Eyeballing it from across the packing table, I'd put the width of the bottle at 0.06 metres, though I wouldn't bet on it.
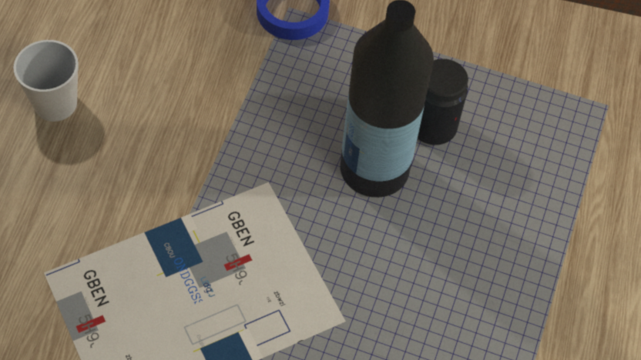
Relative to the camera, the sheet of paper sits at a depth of 1.41 metres.
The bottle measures 0.09 metres across.
